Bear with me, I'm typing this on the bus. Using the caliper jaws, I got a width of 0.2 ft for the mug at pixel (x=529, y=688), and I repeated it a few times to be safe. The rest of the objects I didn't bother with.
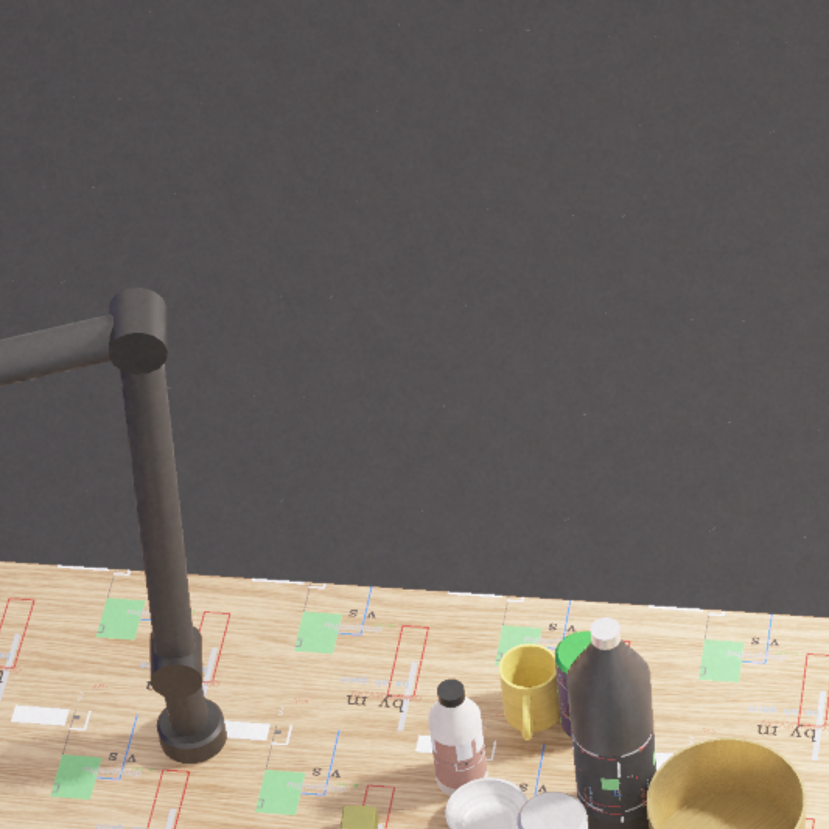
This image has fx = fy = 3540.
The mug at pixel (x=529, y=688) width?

0.2 ft

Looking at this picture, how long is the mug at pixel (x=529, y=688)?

0.3 ft

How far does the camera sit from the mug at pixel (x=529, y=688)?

13.3 ft

